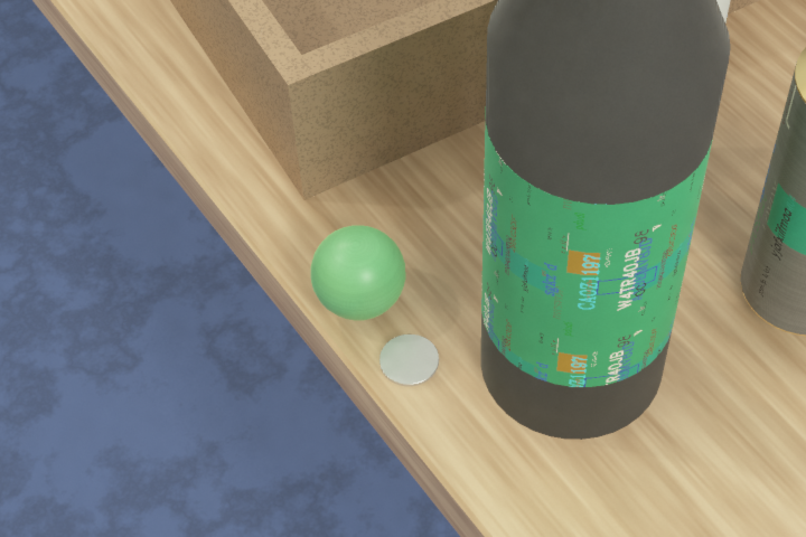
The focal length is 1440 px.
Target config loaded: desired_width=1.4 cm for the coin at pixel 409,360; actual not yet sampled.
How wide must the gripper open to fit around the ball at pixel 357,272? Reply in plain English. roughly 3.9 cm
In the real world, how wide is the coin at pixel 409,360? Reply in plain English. Roughly 2.4 cm.
